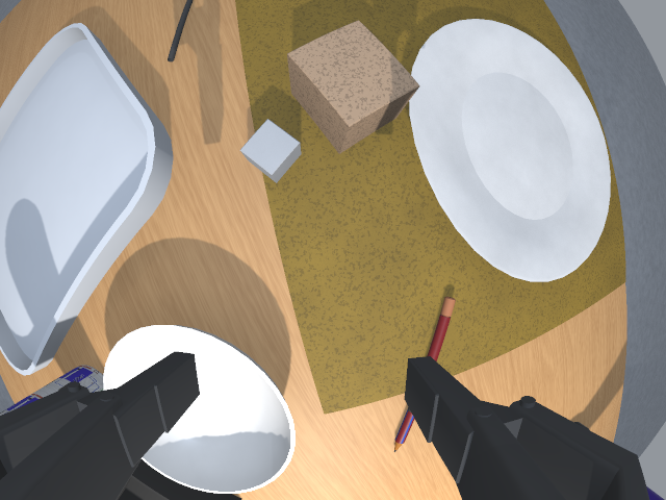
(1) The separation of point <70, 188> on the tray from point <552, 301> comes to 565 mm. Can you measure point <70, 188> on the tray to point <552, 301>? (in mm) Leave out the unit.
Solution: 565
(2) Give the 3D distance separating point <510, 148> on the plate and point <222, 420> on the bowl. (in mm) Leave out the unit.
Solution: 408
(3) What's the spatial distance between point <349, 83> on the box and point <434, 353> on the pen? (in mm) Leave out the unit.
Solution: 238
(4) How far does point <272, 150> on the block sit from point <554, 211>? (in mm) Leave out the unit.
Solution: 304
